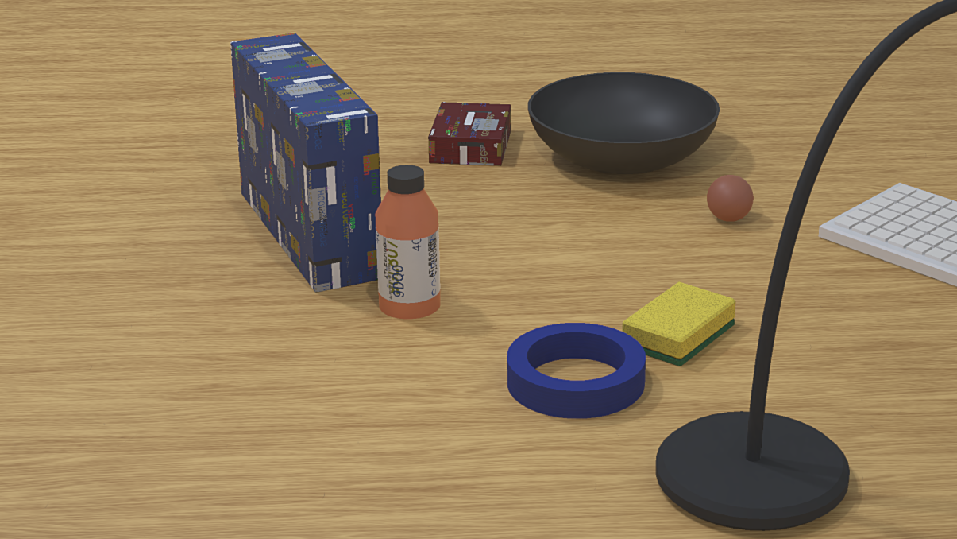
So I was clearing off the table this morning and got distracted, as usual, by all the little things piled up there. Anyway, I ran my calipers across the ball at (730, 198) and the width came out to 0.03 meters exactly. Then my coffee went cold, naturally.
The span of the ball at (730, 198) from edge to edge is 0.03 meters.
